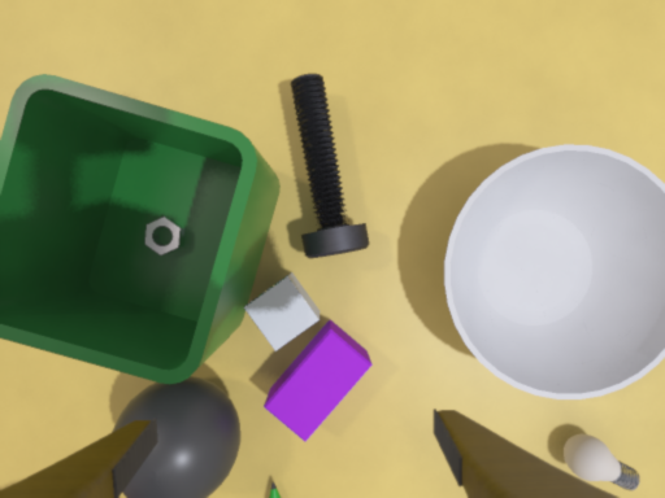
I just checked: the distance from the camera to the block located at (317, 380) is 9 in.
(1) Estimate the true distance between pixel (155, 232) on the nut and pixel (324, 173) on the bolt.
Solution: 4.2 in.
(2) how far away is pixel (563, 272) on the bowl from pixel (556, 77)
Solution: 4.8 in.
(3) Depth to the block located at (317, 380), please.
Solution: 9 in.
